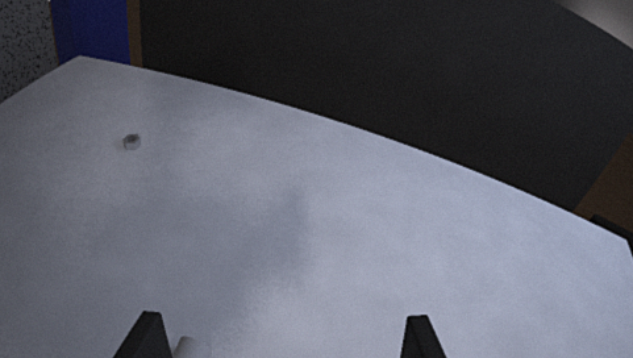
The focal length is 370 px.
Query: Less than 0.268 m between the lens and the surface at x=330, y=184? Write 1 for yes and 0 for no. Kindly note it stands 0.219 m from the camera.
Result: 1
